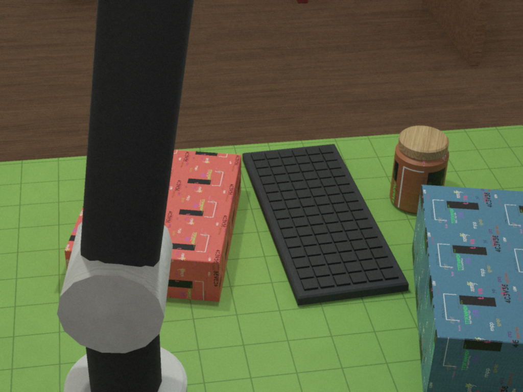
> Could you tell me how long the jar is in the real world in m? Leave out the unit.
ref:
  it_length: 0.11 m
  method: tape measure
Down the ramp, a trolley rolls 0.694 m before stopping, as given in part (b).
0.11
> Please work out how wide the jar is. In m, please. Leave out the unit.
0.065
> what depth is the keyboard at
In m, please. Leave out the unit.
1.18
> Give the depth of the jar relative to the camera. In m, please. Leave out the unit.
1.185
